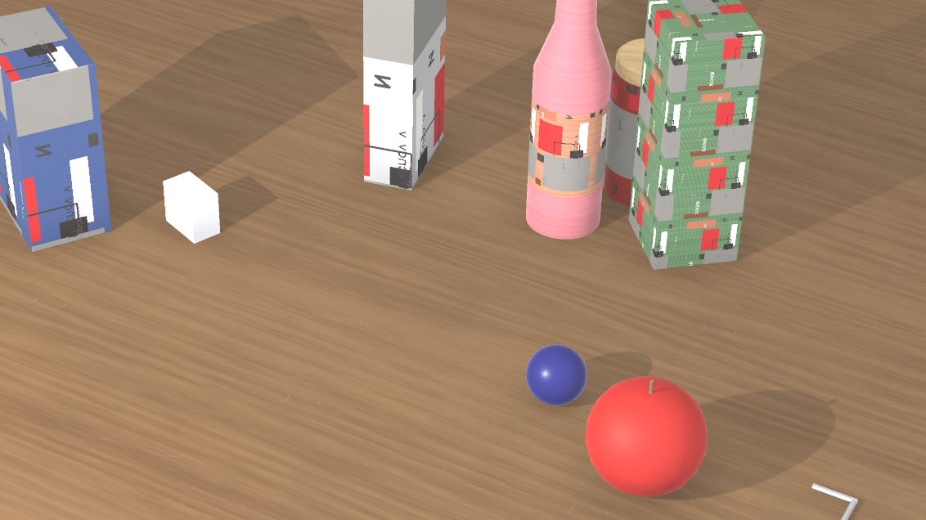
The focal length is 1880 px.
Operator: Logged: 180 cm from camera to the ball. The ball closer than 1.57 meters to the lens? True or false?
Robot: False
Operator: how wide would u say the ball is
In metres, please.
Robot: 0.06 meters
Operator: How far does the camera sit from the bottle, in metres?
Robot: The camera is 1.98 meters from the bottle.
